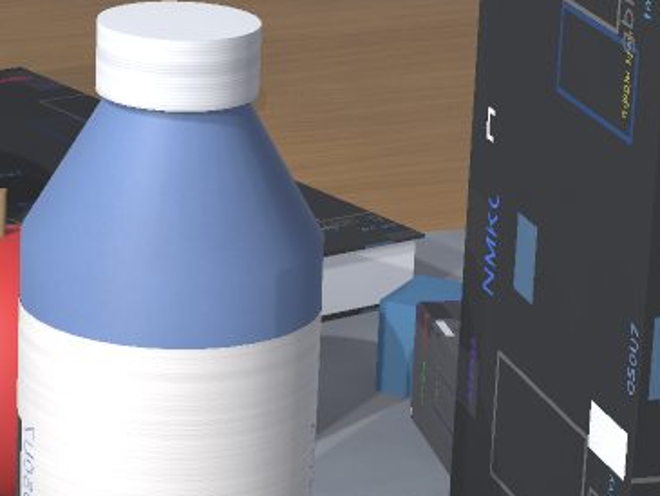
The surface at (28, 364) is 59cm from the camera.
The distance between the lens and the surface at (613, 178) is 57cm.
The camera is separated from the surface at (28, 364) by 59cm.
